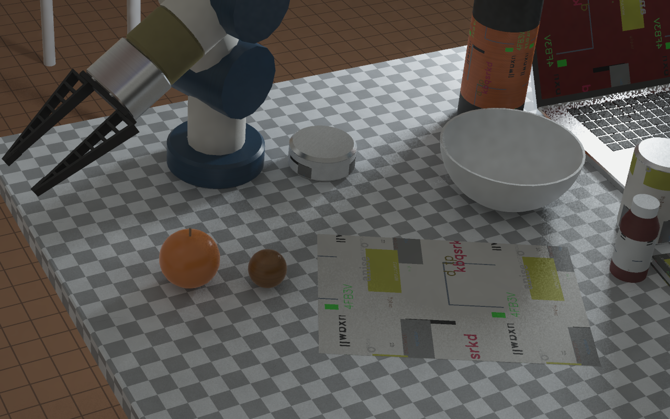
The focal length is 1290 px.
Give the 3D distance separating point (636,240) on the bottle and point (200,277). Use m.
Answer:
0.49
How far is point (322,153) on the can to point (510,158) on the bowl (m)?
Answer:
0.25
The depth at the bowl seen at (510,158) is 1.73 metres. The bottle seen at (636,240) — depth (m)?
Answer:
1.52
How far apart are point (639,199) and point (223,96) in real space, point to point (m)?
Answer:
0.51
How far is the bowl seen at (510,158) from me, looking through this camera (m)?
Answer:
1.73
